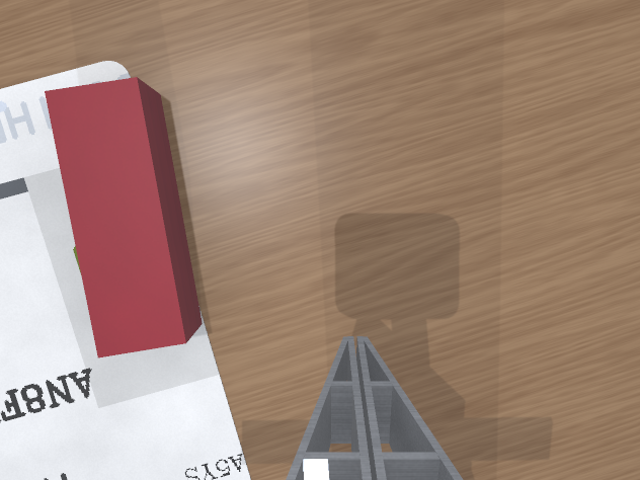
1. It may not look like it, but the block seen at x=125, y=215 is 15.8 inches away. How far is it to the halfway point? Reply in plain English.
Going by the figure you gave, it's 7.9 inches.
